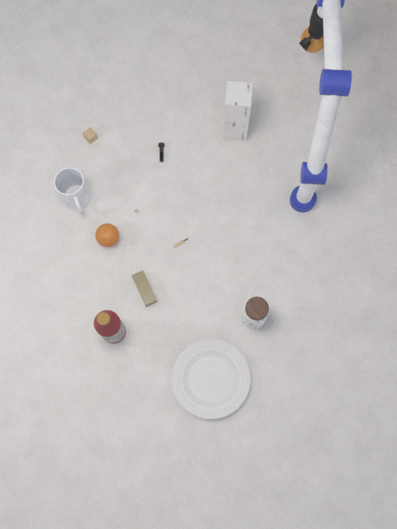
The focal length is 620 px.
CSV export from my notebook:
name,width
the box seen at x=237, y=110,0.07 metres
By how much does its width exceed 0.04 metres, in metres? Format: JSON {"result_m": 0.03}
